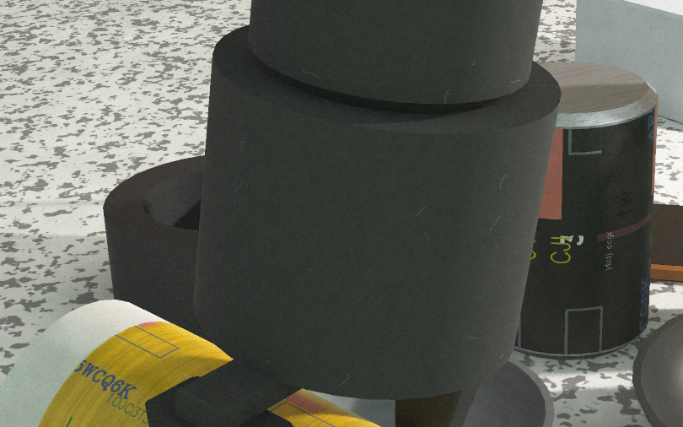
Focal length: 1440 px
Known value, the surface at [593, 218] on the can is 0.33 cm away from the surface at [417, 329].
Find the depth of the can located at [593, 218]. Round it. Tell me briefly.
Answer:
Somewhere near 0.58 meters.
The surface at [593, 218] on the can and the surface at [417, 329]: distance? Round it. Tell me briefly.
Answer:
It looks closer to 0.33 meters, so I'd double-check that 0.33 cm.
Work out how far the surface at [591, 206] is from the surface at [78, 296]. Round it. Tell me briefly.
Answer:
The distance is about 0.25 meters.
